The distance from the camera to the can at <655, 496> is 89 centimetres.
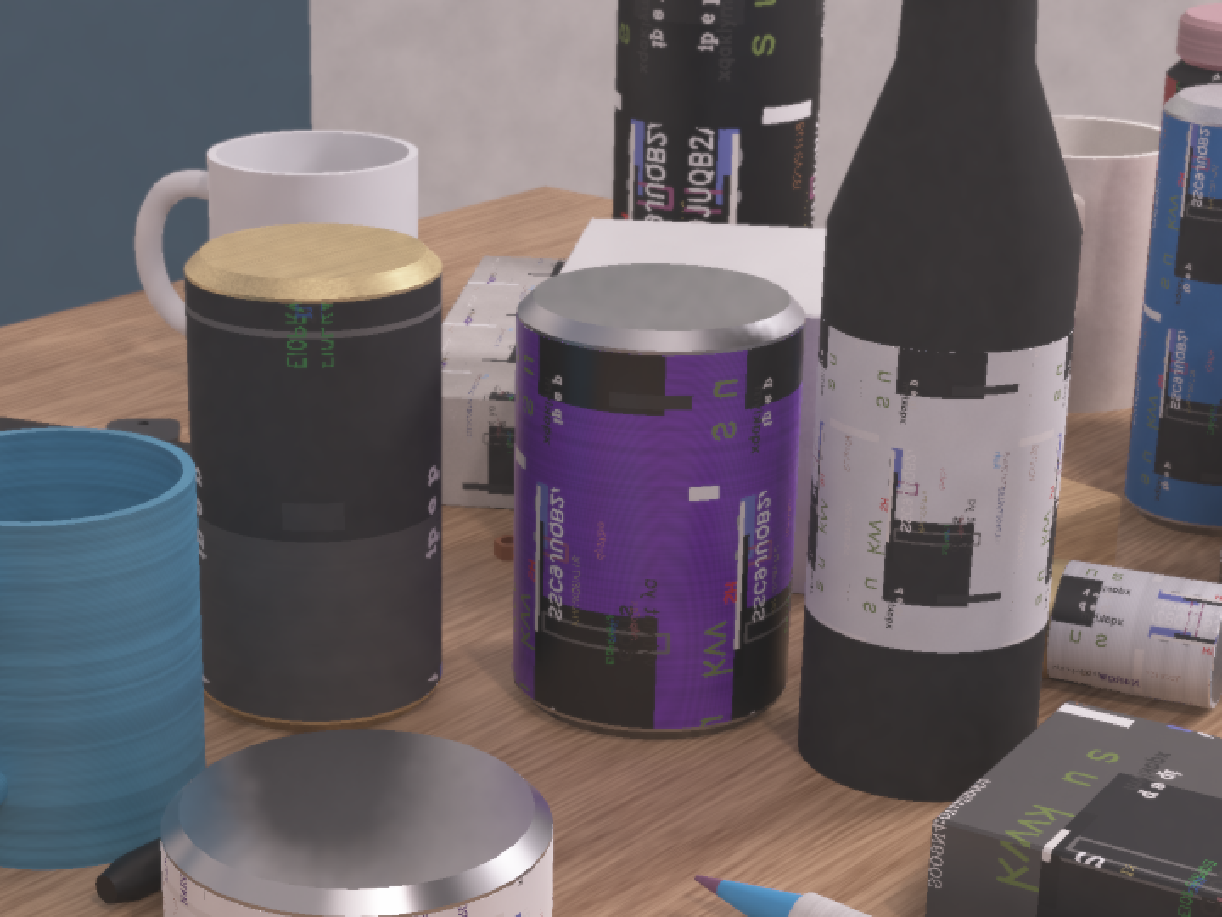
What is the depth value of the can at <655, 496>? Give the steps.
Distance from the camera ~ 89.0 cm (as stated)
So the depth is 89.0 cm.
